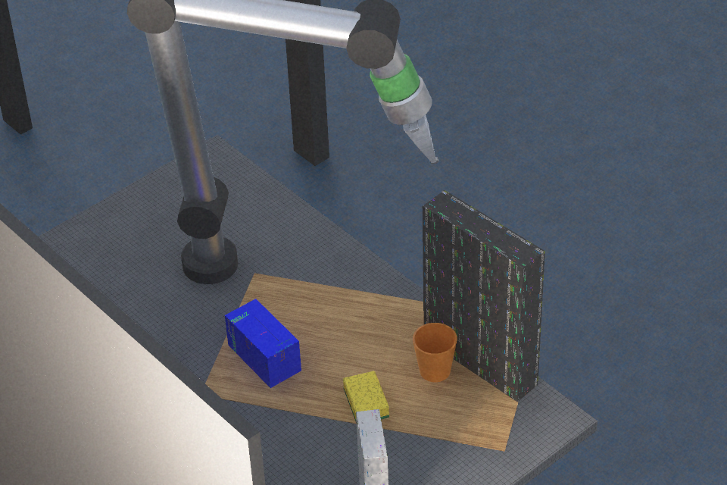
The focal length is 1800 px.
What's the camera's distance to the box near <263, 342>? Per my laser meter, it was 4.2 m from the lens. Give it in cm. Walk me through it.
Distance from the camera ≈ 420.0 cm (your figure)
Answer: 420.0 cm
